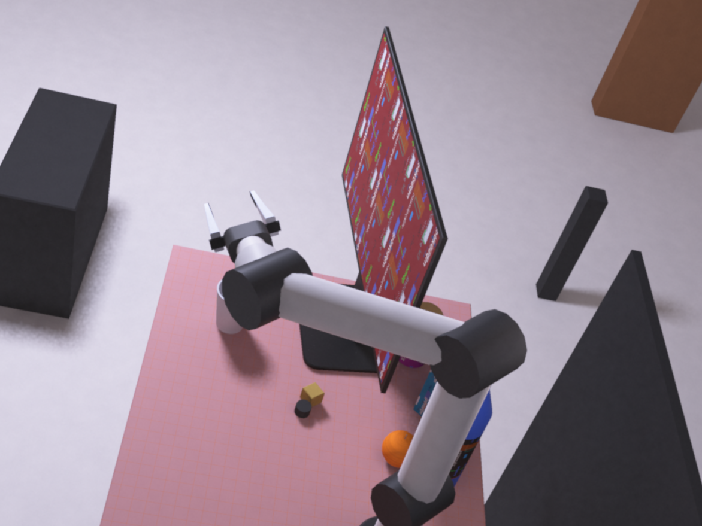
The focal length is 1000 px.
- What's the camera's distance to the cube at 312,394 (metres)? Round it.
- around 1.7 m
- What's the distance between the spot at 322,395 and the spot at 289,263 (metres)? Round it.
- around 0.5 m
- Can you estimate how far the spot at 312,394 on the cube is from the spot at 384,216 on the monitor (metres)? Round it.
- around 0.3 m
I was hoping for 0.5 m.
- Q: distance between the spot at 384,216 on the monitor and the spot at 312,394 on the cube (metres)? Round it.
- around 0.3 m
